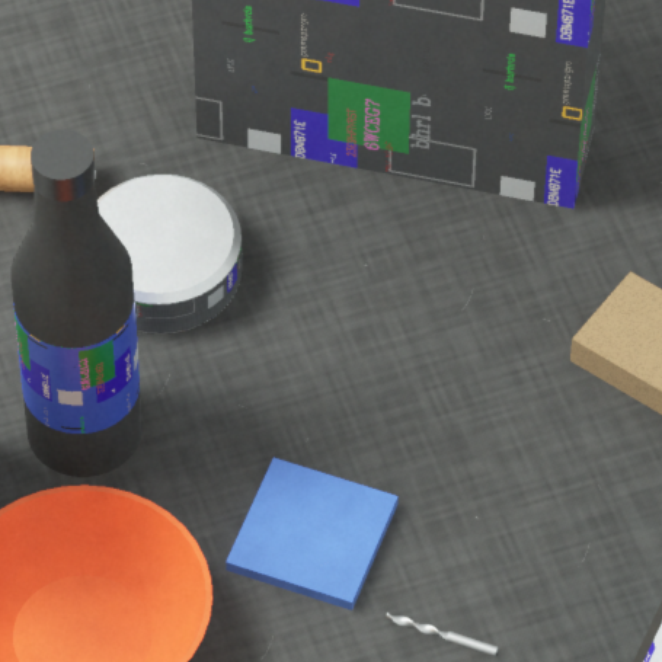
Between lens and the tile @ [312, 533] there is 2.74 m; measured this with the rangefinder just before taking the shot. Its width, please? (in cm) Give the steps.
Distance ≈ 274.0 cm (from the question)
Edges: (249, 513), (375, 553)
Size in pixels = √((375 - 249)² + (553 - 513)²) = 132 px
Focal length ≈ 4050 px
Actual size = distance × size in pixels / focal length = 274.0 × 132 / 4050 = 8.9 cm
